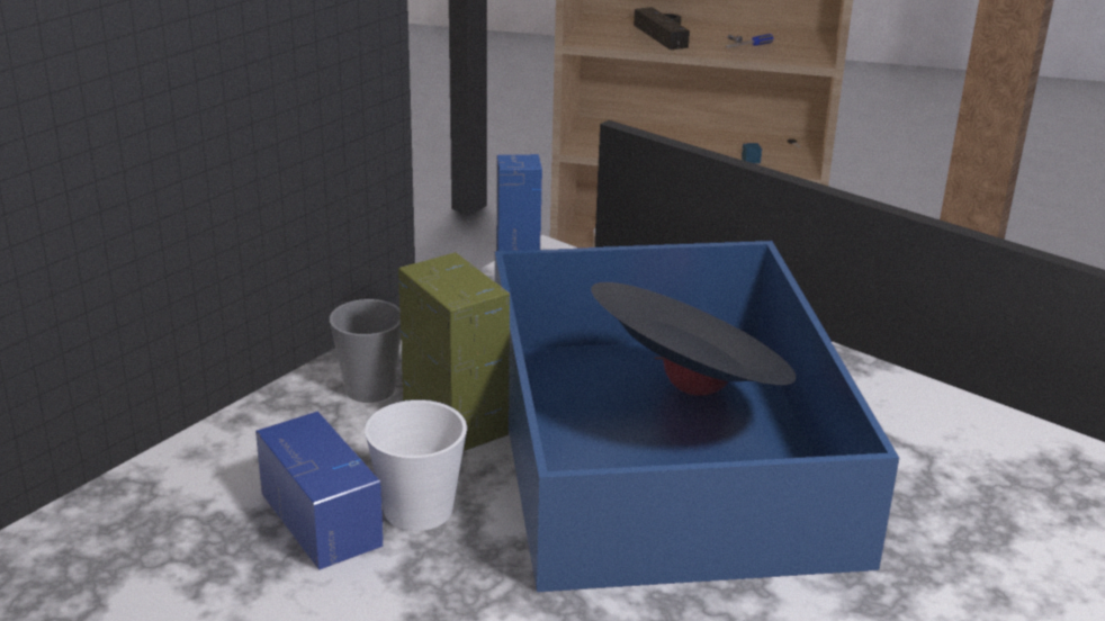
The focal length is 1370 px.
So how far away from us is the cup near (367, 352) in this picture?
It's about 136.8 centimeters away.
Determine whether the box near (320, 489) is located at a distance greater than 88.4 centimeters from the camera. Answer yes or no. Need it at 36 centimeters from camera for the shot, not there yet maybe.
Yes.
